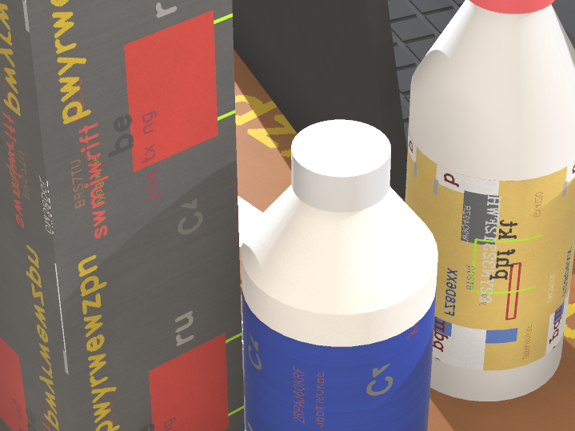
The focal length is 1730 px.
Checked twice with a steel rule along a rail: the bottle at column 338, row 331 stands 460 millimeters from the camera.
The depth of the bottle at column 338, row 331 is 460 millimeters.
